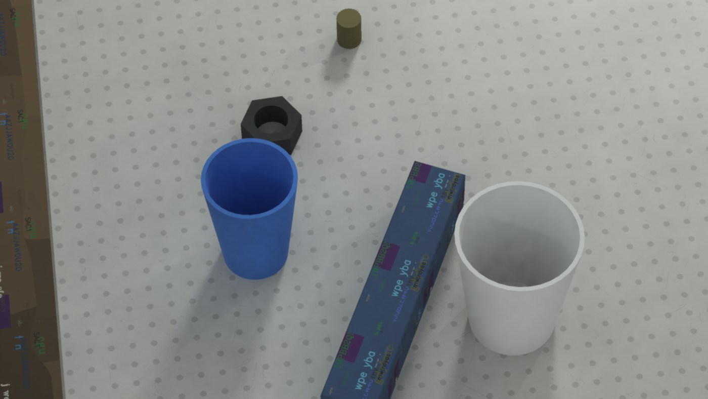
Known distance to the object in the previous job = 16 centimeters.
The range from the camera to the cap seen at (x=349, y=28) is 170 centimeters.
